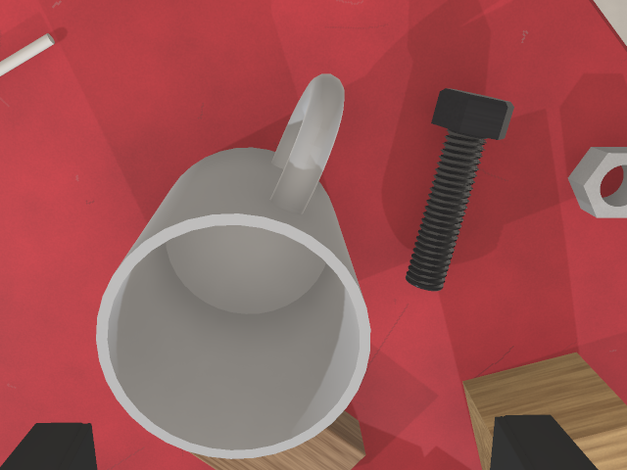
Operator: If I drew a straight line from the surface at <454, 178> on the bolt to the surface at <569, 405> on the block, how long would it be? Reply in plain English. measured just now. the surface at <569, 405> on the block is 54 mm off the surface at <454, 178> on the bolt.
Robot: The segment joining the surface at <454, 178> on the bolt and the surface at <569, 405> on the block has a length of 54 mm.
